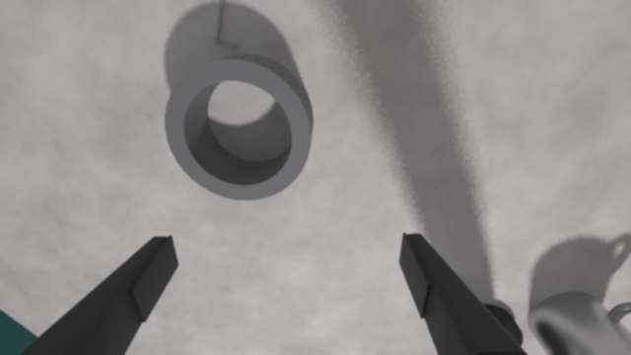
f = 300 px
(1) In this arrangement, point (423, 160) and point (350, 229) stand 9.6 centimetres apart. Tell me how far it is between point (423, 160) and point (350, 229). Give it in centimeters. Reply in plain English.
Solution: 9.6 centimetres
